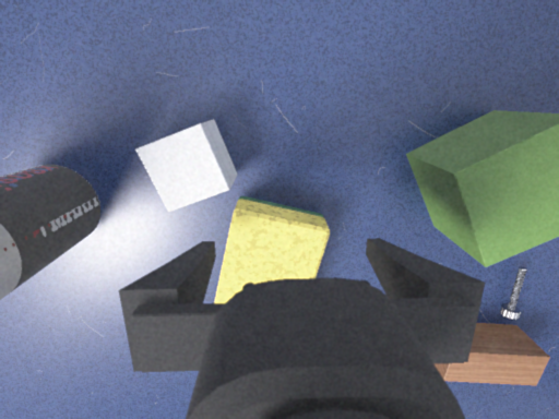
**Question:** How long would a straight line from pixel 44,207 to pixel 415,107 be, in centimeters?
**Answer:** About 21.4 cm.

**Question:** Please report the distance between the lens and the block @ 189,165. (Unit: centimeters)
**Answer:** About 16 cm.

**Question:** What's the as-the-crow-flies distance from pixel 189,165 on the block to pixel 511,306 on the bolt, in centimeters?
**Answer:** About 24.8 cm.

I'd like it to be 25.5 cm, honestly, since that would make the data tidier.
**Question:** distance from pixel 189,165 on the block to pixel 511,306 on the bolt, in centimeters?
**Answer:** About 24.8 cm.

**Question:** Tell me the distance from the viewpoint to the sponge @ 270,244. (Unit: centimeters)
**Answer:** About 18.5 cm.

